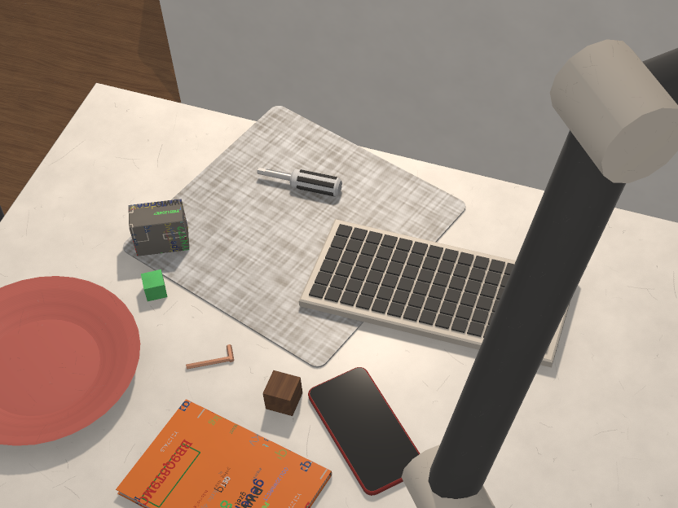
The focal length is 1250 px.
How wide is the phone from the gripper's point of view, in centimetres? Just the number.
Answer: 7
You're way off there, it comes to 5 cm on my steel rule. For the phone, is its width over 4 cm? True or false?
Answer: true
